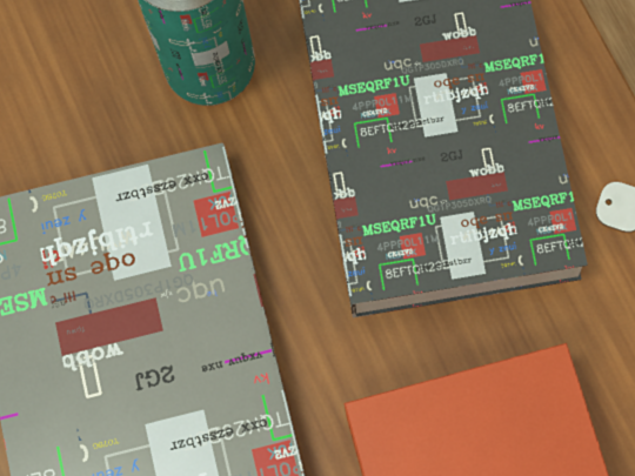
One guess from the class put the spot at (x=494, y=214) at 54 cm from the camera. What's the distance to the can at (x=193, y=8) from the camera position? 78 cm
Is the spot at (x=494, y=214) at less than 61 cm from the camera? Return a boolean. false
